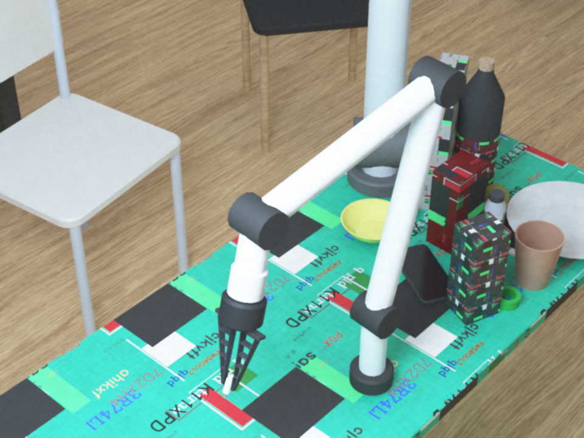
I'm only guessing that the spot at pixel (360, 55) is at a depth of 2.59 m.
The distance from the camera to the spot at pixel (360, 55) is 4.15 m.
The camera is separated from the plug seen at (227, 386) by 1.61 m.
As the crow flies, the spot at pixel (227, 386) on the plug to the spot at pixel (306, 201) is 0.3 m.
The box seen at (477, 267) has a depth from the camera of 1.94 m.
